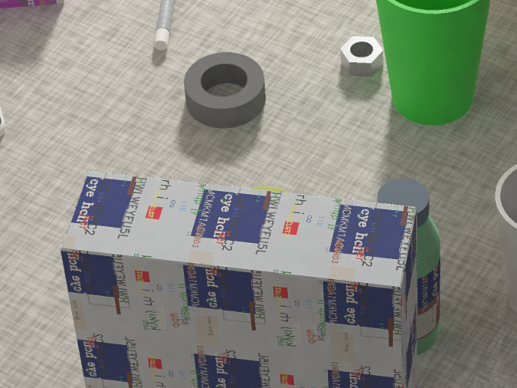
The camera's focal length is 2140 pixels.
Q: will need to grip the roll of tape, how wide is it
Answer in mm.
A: It measures about 54 mm.
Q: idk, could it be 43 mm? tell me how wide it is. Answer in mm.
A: I'd estimate 54 mm.
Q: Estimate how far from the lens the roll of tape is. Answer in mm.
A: Somewhere near 1435 mm.
